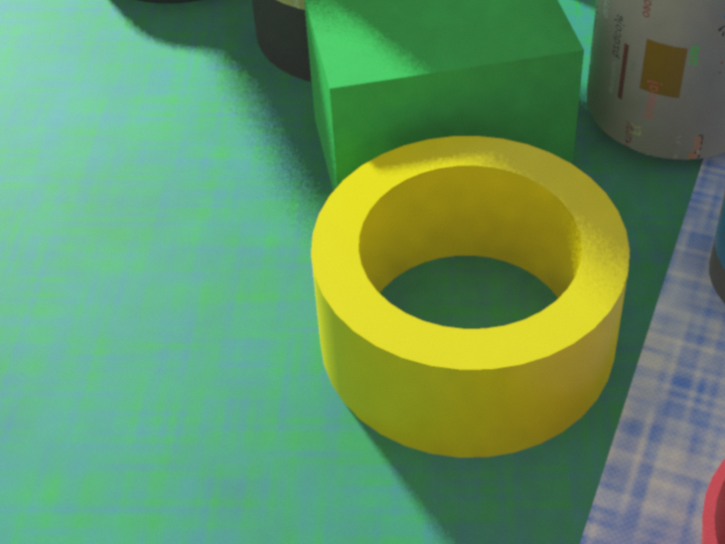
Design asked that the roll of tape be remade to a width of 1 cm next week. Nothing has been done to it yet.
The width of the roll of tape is 10 cm.
